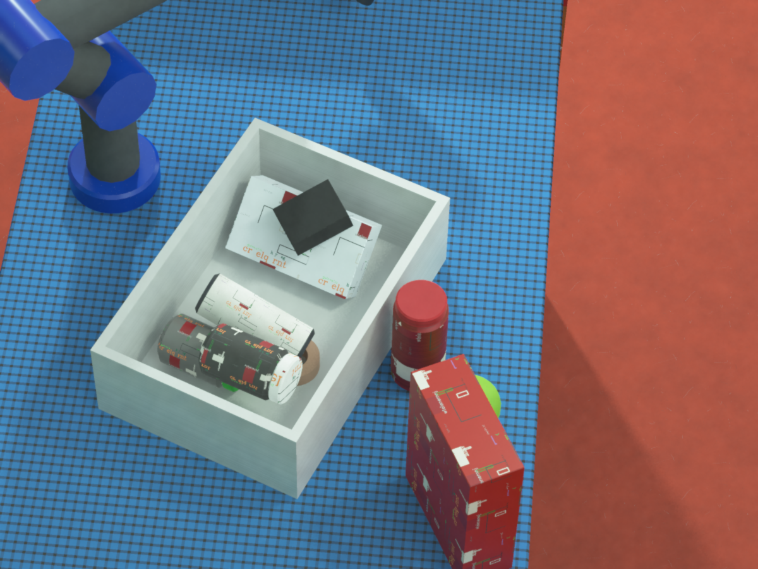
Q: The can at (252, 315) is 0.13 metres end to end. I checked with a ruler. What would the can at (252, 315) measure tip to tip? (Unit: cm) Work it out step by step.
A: Real span ~ 13.0 cm (as stated)
No estimate is needed, so the answer is 13.0 cm.
